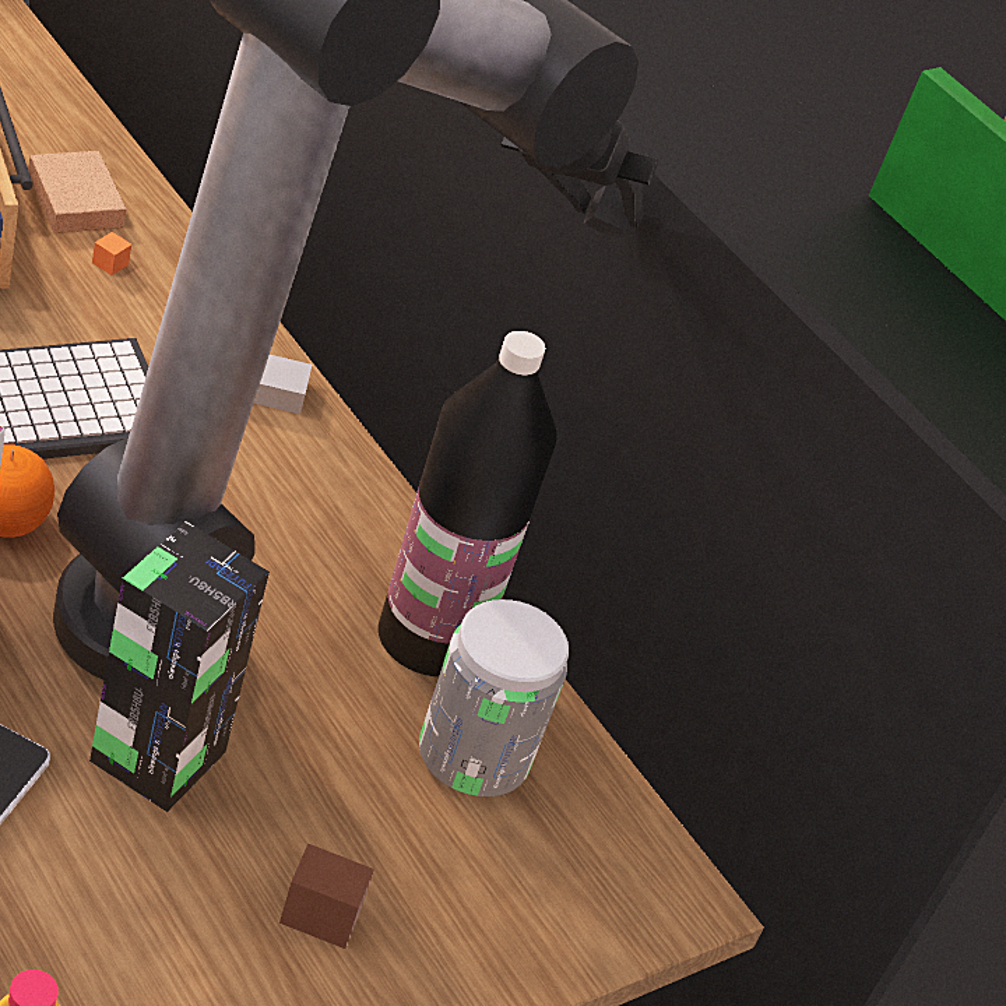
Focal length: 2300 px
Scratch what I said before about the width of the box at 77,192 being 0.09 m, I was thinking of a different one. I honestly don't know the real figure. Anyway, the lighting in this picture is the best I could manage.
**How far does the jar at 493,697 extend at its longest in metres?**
0.15 m

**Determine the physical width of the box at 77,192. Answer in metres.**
0.07 m

